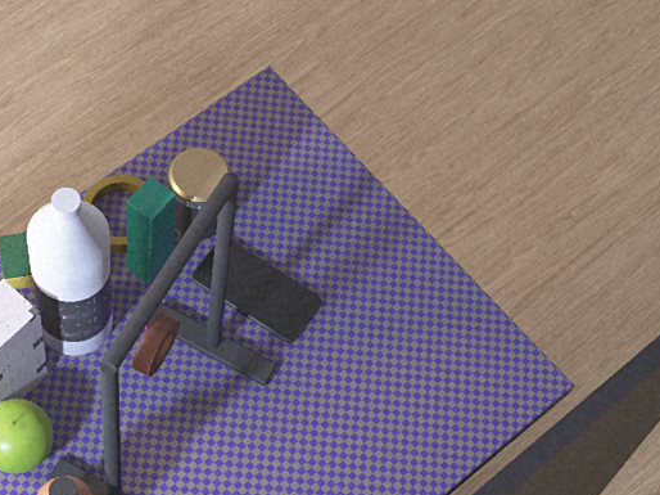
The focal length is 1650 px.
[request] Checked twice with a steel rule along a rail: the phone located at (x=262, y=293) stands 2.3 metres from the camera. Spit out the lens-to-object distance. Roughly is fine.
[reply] 2.3 metres.
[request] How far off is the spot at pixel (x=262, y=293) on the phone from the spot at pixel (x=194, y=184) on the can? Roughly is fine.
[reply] ~0.2 metres.
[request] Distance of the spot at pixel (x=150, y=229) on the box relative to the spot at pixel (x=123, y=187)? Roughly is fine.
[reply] ~0.2 metres.
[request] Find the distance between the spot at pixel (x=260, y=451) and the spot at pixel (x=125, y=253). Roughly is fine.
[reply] ~0.3 metres.
